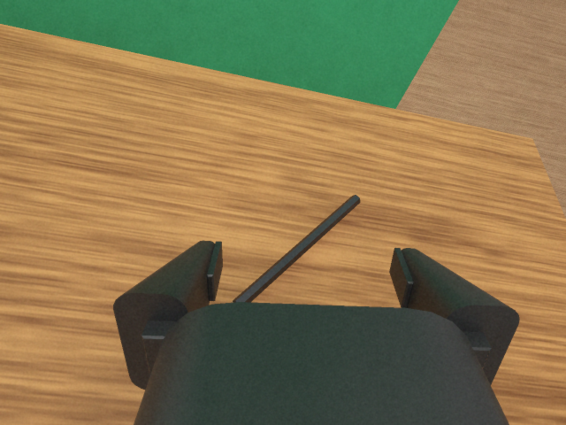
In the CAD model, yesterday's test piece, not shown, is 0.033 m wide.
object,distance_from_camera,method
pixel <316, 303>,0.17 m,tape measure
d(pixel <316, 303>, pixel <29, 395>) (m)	0.105
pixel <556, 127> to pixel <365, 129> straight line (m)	2.169
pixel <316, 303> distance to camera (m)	0.17
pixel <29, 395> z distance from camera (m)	0.131
